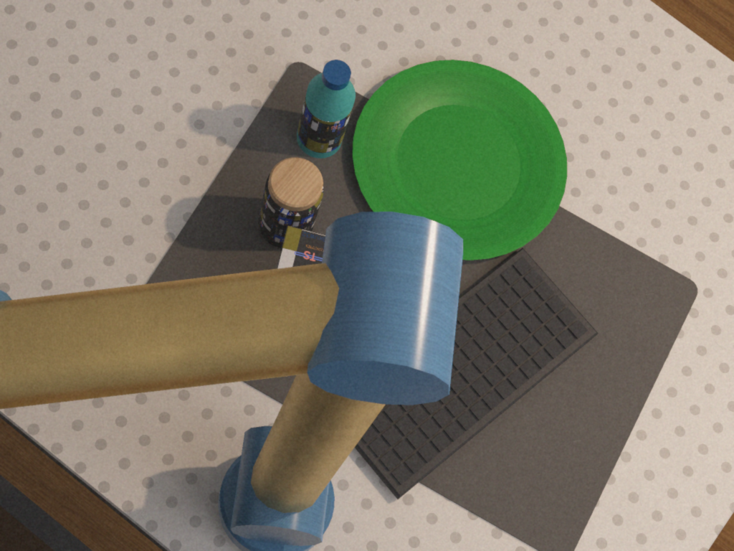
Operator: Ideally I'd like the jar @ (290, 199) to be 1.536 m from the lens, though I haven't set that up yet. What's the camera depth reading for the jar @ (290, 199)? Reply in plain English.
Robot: 1.534 m, roughly.
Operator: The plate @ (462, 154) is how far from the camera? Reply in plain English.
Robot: Depth: 1.716 m.
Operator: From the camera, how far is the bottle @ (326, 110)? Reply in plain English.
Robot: About 1.583 m.
